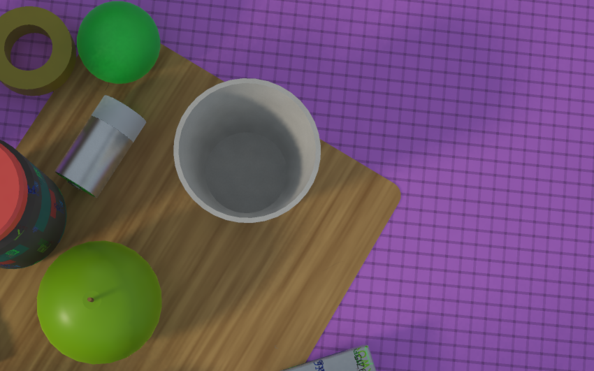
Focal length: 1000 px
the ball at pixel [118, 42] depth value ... 64.3cm
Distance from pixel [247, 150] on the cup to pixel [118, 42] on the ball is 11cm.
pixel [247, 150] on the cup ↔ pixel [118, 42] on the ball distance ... 11cm
